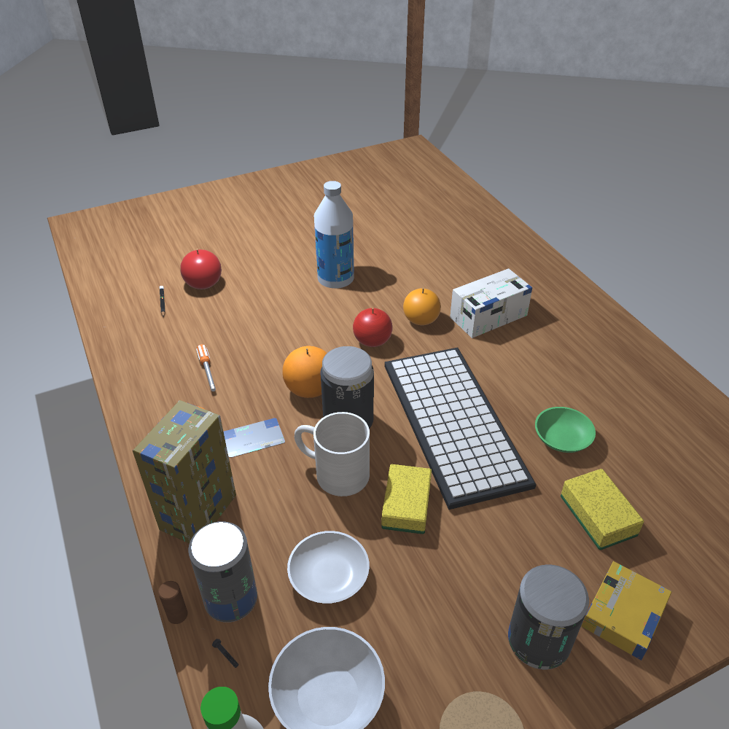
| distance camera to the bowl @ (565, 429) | 44 inches. |
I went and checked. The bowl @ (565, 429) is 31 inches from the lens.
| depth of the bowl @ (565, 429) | 31 inches. |
